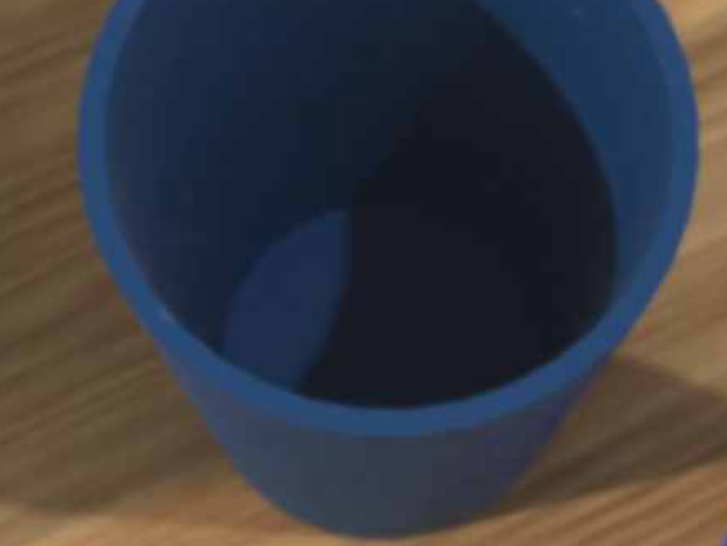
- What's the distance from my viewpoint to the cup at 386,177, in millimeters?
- 497 millimetres
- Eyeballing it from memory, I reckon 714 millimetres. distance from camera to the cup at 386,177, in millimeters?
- 497 millimetres
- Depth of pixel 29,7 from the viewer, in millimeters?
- 519 millimetres
